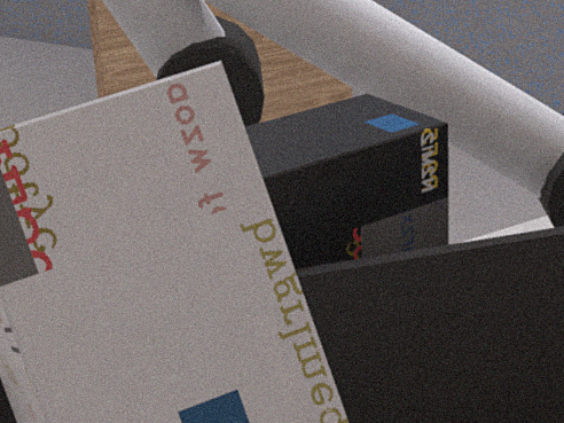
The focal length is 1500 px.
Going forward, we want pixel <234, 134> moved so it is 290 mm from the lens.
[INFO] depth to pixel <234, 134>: 321 mm
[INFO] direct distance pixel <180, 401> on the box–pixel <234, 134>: 58 mm
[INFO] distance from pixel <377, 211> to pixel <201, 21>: 211 mm
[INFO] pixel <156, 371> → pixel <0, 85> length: 3791 mm
